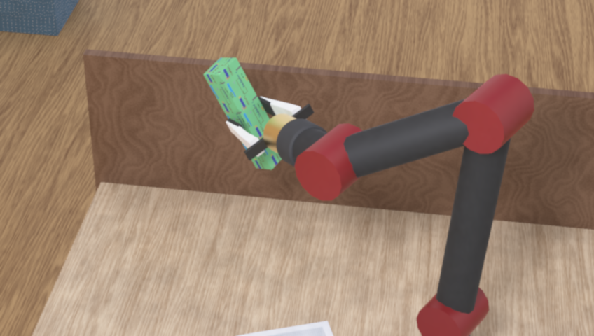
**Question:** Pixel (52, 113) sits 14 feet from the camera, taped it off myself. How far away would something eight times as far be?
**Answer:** 112 feet

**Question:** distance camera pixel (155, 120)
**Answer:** approximately 7.6 feet

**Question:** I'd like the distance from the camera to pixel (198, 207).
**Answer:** approximately 7.7 feet

